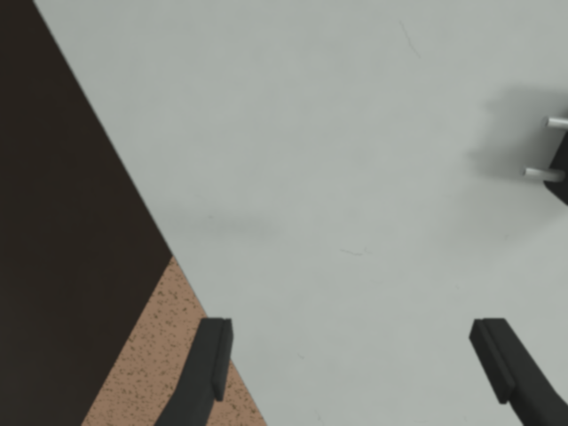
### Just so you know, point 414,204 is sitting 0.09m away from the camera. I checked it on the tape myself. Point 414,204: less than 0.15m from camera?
Yep

